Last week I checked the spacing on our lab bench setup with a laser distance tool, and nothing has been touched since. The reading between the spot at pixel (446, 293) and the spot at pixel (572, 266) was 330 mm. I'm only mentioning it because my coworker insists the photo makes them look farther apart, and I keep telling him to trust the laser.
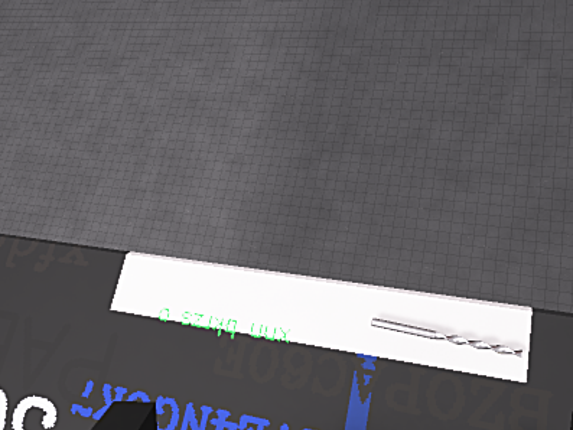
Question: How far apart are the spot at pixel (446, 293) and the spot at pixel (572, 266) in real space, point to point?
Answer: 330 mm

